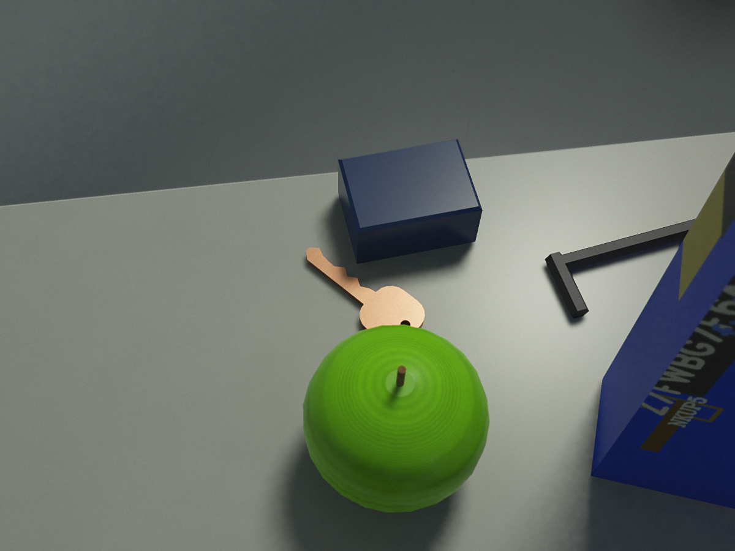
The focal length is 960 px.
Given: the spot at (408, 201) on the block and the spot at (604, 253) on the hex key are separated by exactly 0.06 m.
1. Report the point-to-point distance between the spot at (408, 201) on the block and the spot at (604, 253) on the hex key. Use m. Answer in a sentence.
Measured point to point, the spot at (408, 201) on the block and the spot at (604, 253) on the hex key are 0.06 m apart.
